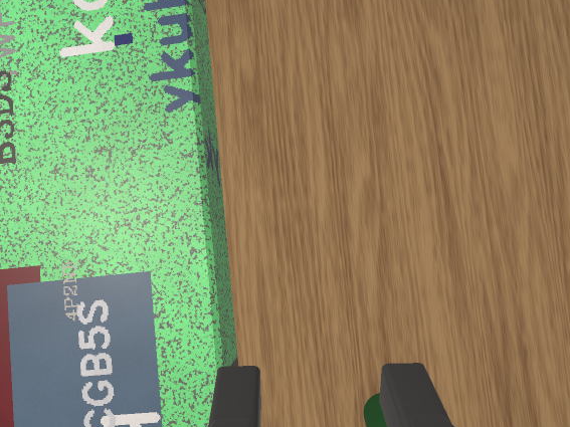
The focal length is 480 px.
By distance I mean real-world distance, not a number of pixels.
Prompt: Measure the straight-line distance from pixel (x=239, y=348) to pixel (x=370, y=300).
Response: The direct distance between pixel (x=239, y=348) and pixel (x=370, y=300) works out to 12.2 inches.

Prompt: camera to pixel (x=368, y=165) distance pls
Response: The z-distance from the camera to pixel (x=368, y=165) is 42.5 inches.

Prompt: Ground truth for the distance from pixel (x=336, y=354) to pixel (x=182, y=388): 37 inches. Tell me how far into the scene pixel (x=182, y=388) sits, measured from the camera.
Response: Measured from the camera, pixel (x=182, y=388) is 6.2 inches away.

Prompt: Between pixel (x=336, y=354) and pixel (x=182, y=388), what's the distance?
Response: Measured point to point, pixel (x=336, y=354) and pixel (x=182, y=388) are 37 inches apart.

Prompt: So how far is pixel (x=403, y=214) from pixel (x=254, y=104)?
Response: Pixel (x=403, y=214) and pixel (x=254, y=104) are 16.5 inches apart.

